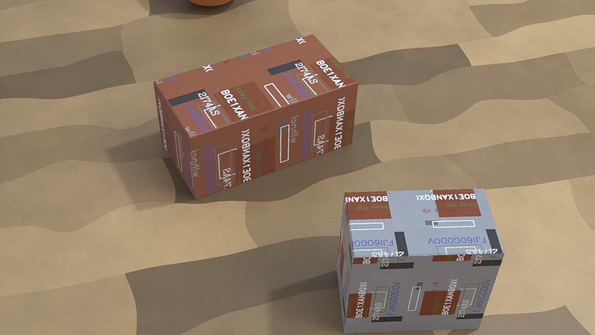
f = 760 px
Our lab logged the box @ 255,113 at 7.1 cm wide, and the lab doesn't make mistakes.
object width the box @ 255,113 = 7.1 cm
